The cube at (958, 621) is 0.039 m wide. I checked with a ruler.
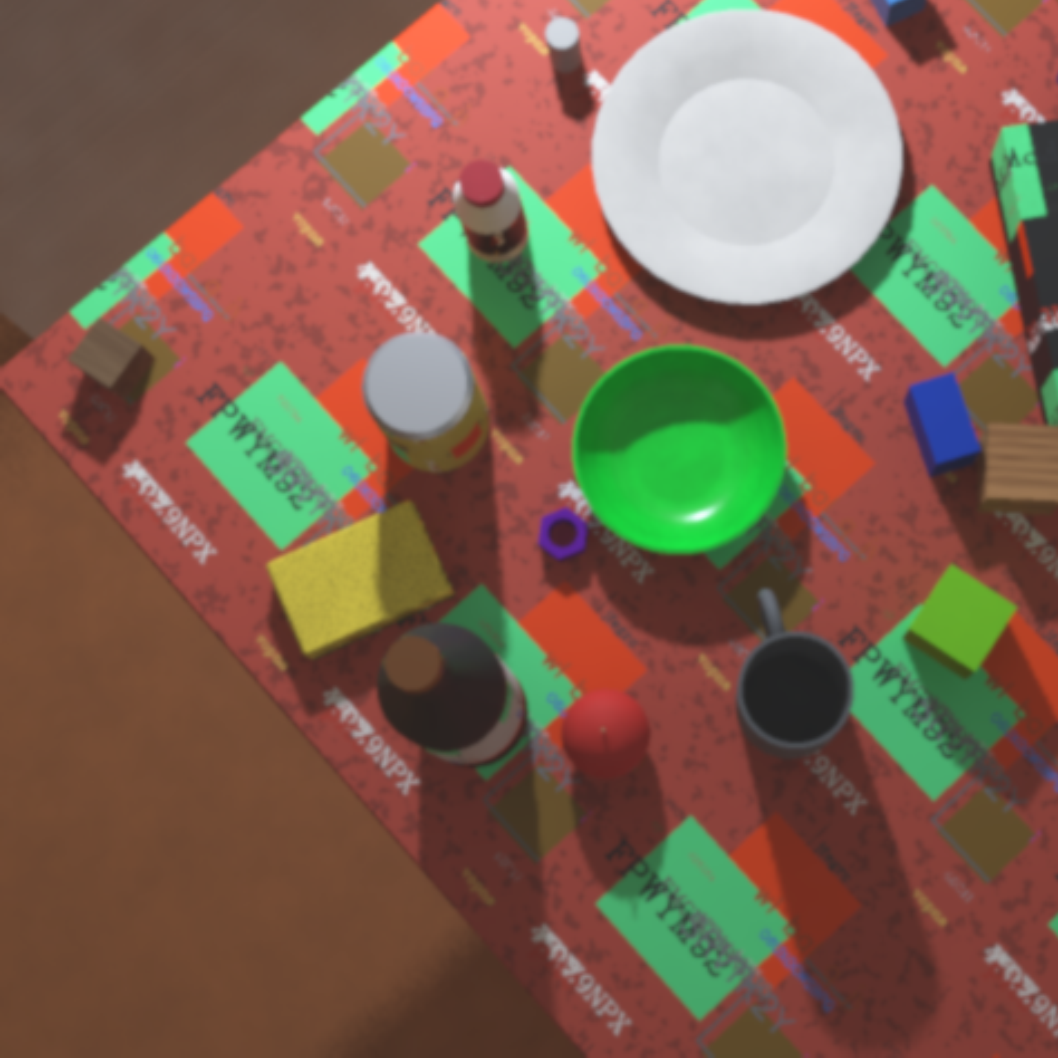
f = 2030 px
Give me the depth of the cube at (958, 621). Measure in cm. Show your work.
Real size ~ 3.9 cm (from the question)
Edges: (928, 602), (991, 643)
Size in pixels = sqrt((991 - 928)**2 + (643 - 602)**2) = 75 px
Depth = focal length * real size / size in pixels = 2030 * 3.9 / 75 = 105.6 cm
